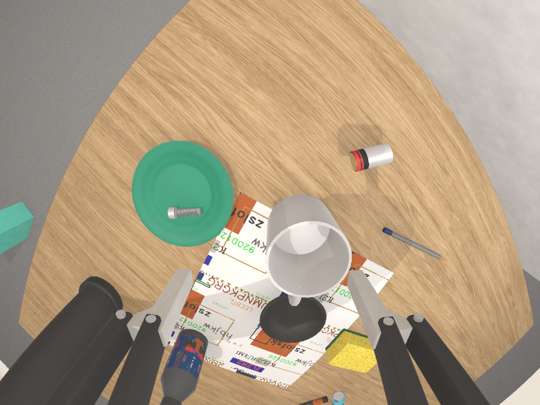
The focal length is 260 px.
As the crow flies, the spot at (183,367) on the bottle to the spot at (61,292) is 12.6 inches.
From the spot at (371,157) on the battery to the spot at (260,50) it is 7.4 inches.
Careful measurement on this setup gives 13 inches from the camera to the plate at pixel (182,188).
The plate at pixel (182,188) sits 13 inches from the camera.
